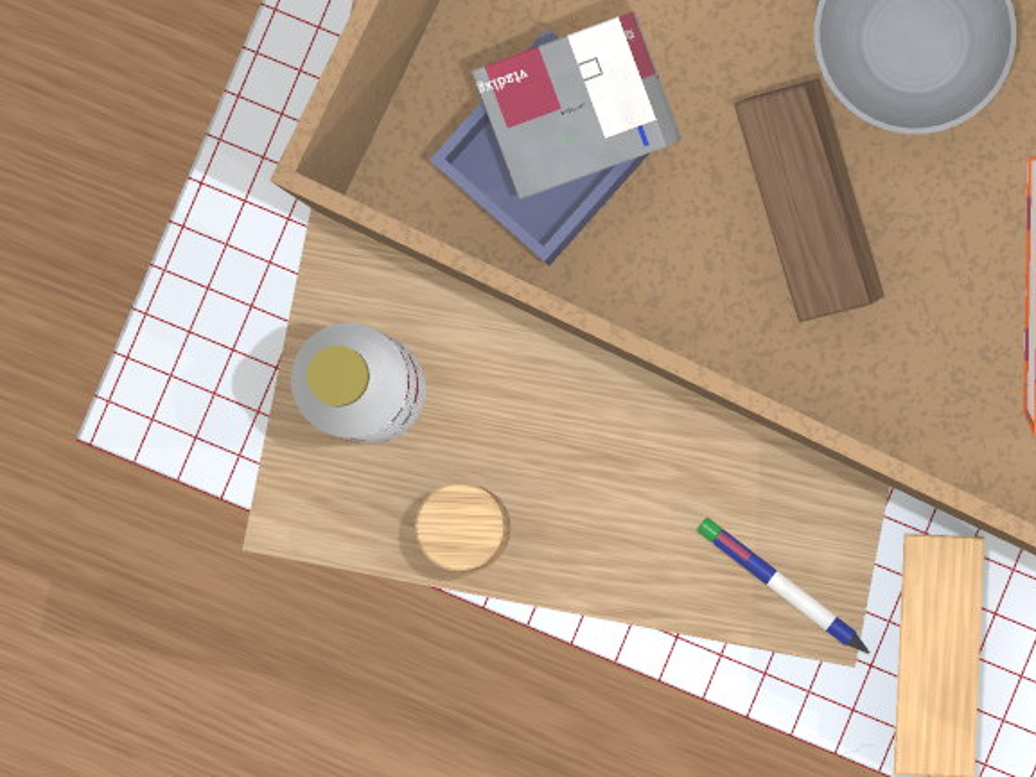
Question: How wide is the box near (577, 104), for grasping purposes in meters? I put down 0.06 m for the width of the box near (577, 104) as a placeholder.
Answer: 0.09

